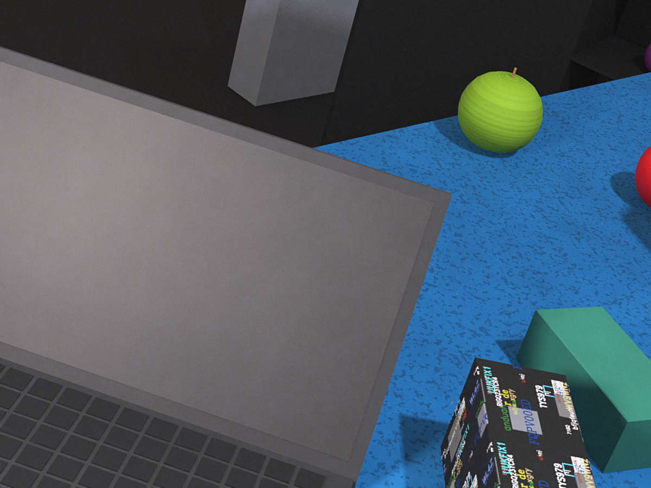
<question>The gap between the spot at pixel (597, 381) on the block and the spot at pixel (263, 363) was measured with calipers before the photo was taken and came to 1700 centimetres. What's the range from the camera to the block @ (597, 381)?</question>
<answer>82.2 centimetres, roughly.</answer>
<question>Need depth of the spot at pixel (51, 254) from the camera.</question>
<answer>I'd say 74.7 centimetres.</answer>
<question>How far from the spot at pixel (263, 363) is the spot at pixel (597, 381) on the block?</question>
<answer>1700 centimetres can't be right. It looks like about 24 centimetres.</answer>
